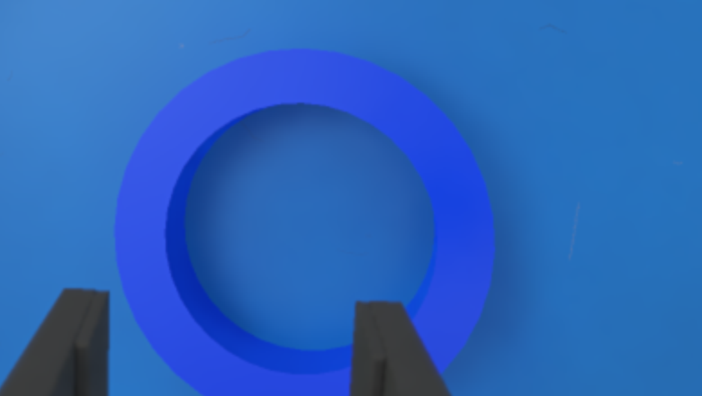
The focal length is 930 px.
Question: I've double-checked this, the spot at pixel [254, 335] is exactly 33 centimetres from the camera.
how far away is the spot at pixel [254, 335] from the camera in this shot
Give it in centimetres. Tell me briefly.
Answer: From what you told me, 33 centimetres.

